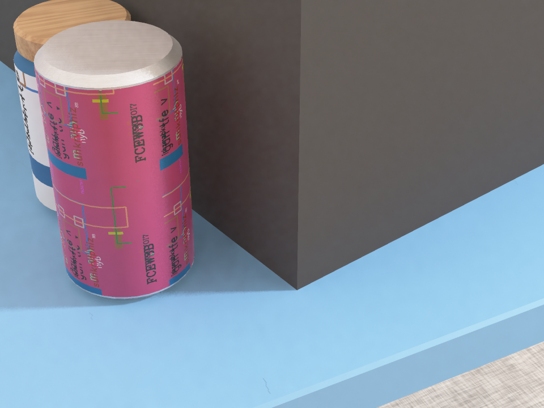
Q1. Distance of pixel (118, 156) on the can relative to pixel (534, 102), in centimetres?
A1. 24.6

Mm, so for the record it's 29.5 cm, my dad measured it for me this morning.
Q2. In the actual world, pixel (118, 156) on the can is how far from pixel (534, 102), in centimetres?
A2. 29.5

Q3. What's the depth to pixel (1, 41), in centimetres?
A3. 81.6

